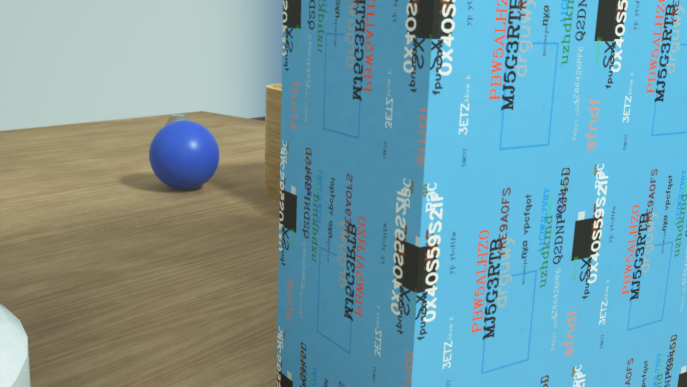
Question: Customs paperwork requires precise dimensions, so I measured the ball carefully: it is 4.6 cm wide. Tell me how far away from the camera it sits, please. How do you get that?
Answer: True size = 4.6 cm (your figure)
Edge pixels: (149, 155), (219, 155)
Apparent size = 219 − 149 = 70 px
Focal length ≈ 790 px
Depth = focal length × true size / apparent size = 790 × 4.6 / 70 = 51.9 cm
